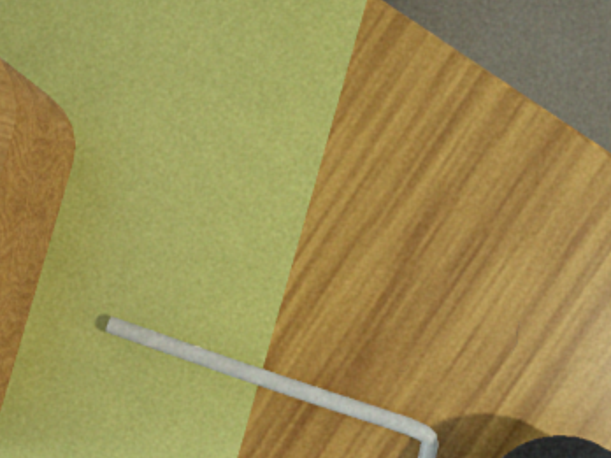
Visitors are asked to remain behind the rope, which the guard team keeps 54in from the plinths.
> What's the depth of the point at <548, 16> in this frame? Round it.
I'd say 34in.
